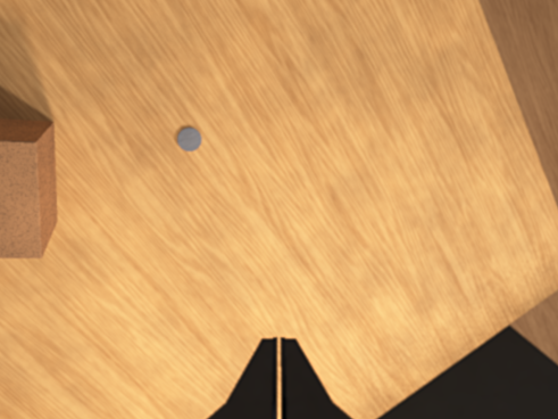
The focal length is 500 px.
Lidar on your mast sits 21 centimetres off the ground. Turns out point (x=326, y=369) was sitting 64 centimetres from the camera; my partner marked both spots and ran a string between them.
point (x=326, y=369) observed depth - 64 centimetres
